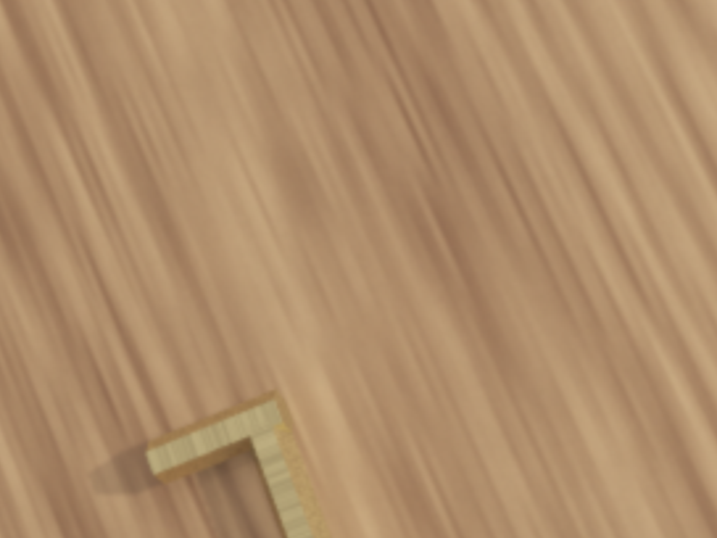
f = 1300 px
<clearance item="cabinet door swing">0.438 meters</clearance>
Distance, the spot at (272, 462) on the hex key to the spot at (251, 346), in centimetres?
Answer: 2.3 centimetres
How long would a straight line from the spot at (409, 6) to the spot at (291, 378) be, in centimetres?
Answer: 6.9 centimetres
